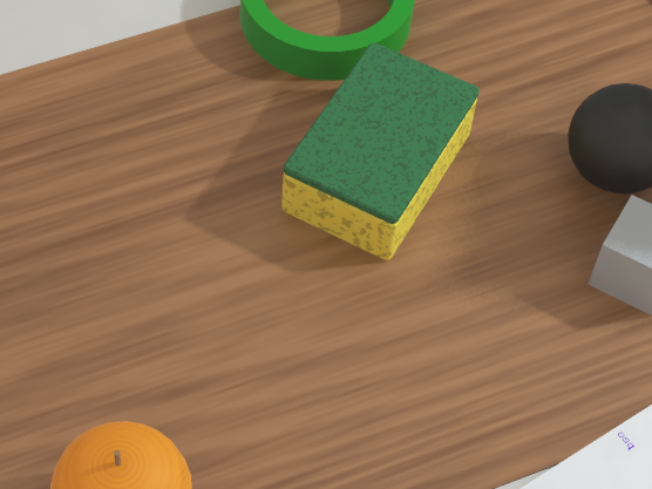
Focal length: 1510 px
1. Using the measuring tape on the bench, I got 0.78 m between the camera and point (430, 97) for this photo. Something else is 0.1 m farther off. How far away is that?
0.88 m
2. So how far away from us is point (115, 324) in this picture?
0.74 m
